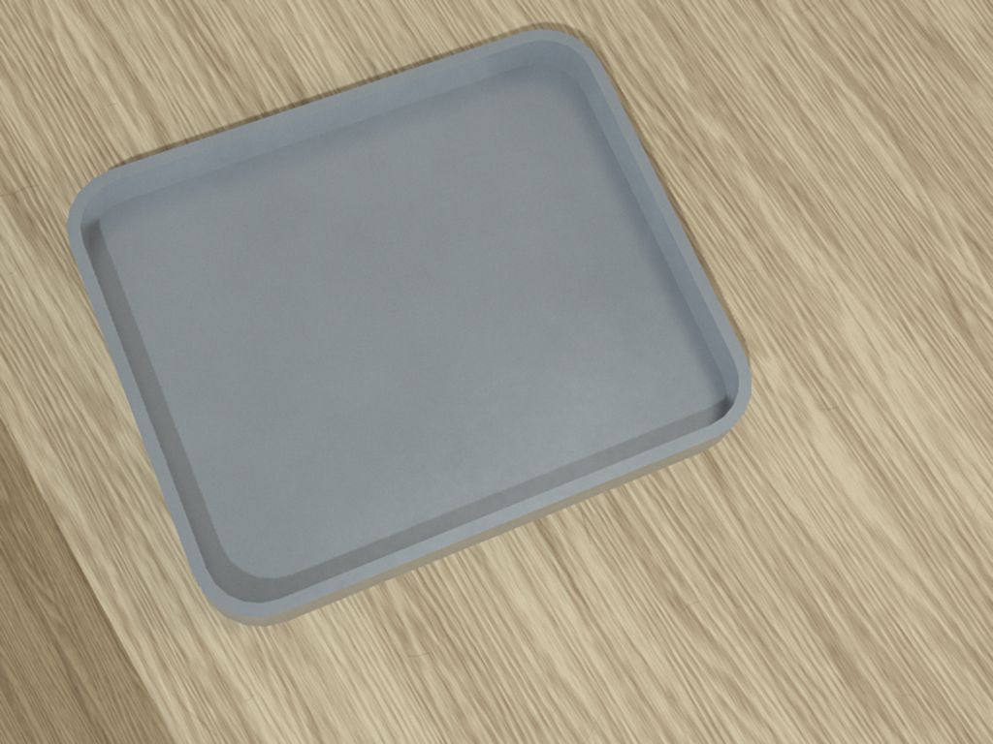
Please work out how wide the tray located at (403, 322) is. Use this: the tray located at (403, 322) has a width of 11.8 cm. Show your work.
Physical size ≈ 11.8 cm (given)
No estimate is needed, so the answer is 11.8 cm.
